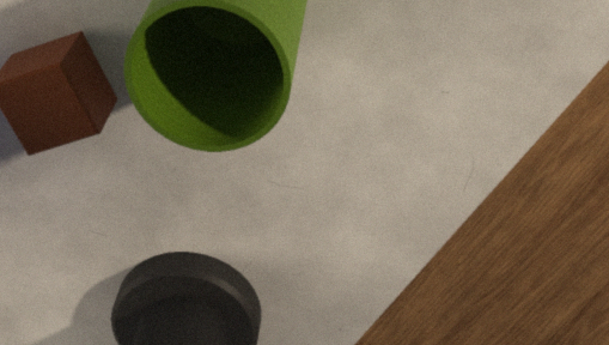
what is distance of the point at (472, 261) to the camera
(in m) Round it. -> about 1.5 meters
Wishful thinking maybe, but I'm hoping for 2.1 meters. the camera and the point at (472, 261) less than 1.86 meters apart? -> yes
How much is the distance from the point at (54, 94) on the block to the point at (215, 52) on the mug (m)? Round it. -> about 0.08 meters
